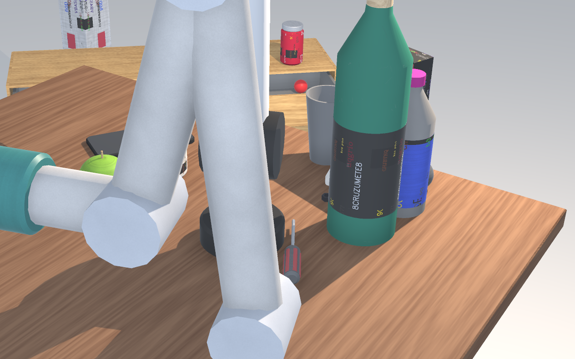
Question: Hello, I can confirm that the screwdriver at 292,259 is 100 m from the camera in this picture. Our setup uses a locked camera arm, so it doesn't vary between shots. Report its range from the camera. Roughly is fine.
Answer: I think there's been a mix-up: it looks like 100 cm, not 100 m.

